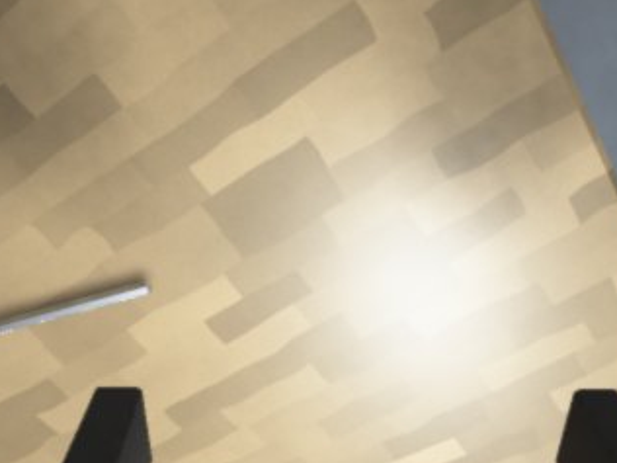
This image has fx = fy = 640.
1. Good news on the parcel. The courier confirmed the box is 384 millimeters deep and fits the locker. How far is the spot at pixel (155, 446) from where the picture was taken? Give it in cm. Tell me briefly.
19.3 centimeters or so.
